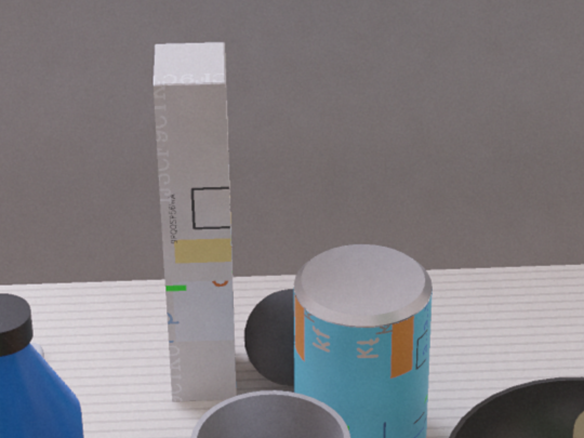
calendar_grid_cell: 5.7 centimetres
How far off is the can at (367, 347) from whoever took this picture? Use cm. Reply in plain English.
92.6 centimetres from the camera.
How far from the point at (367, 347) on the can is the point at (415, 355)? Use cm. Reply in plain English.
roughly 3.3 centimetres
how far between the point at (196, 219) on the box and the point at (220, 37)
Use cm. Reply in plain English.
I get 25.5 centimetres.
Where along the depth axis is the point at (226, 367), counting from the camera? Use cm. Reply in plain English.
102.3 centimetres or so.
